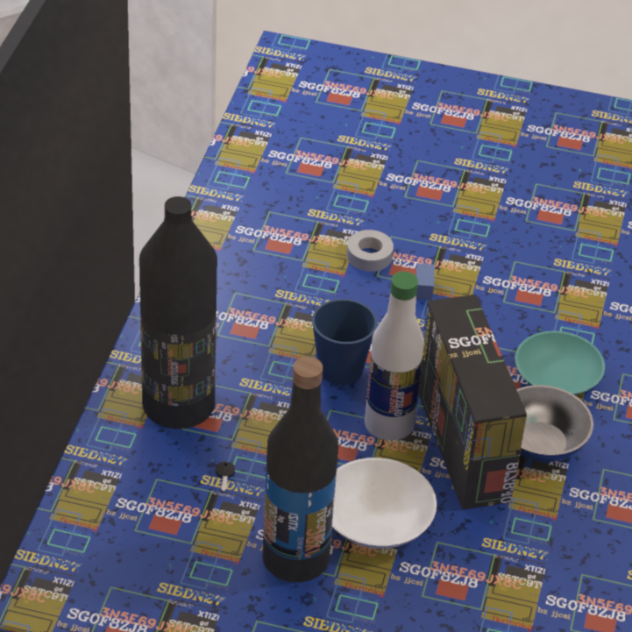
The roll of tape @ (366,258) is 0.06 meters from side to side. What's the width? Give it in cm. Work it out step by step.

Physical size ≈ 6.0 cm (as stated)
No estimate is needed, so the answer is 6.0 cm.
